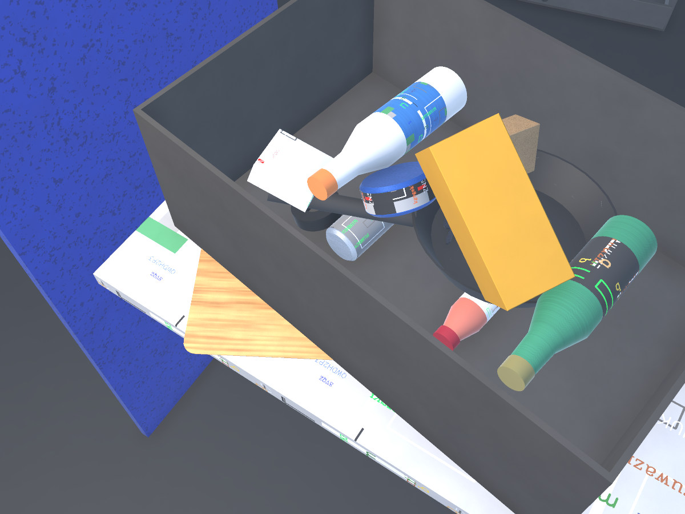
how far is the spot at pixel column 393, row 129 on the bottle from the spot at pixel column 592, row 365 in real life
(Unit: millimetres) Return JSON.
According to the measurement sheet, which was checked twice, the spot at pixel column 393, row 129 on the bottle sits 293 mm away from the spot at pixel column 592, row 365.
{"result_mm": 293}
